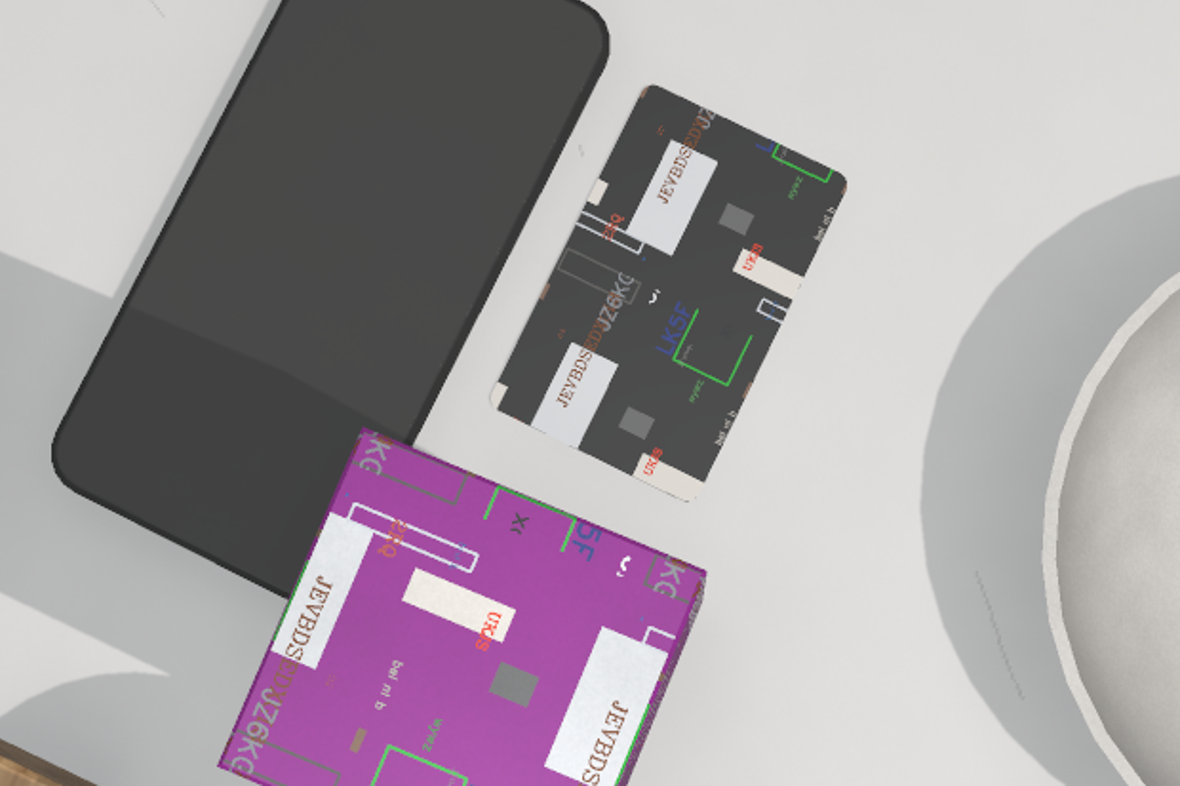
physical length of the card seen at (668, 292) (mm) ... 85
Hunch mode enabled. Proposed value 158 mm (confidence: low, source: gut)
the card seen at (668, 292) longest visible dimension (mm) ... 85
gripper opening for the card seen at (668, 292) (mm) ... 53
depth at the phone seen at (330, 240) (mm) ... 794
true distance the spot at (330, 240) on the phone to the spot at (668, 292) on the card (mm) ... 80
